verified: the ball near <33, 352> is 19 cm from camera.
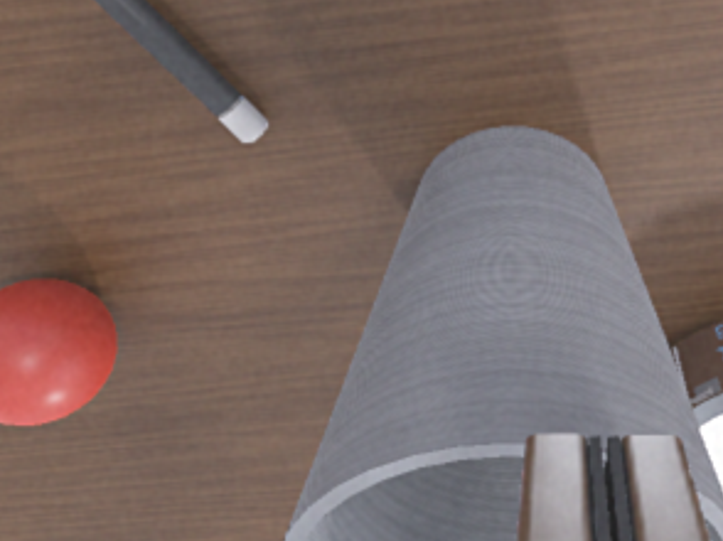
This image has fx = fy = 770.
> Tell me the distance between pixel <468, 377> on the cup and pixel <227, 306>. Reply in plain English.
The segment joining pixel <468, 377> on the cup and pixel <227, 306> has a length of 12 cm.
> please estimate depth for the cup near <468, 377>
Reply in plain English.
The distance from the camera to the cup near <468, 377> is 10.1 cm.
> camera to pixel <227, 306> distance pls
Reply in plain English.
The camera depth at pixel <227, 306> is 21.2 cm.
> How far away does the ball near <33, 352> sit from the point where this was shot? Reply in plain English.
The ball near <33, 352> has a depth from the camera of 19 cm.
